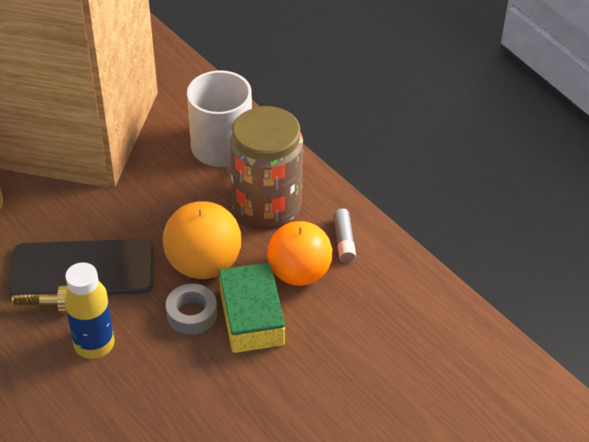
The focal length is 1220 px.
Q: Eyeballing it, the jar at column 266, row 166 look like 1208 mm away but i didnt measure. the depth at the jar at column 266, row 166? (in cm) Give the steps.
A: True span ~ 13.6 cm
Edges: (266, 106), (266, 226)
Span in the image = 226 - 106 = 120 px
Depth = focal length * true span / span in the image = 1220 * 13.6 / 120 = 138.3 cm
